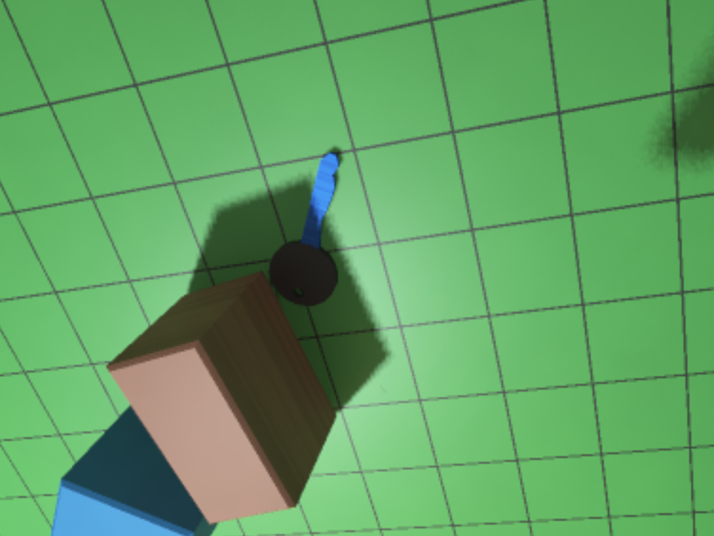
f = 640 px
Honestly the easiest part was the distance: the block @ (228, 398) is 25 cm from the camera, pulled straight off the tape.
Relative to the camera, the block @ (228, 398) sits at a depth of 25 cm.
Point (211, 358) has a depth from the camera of 25 cm.
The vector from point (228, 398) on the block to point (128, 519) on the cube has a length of 9 cm.
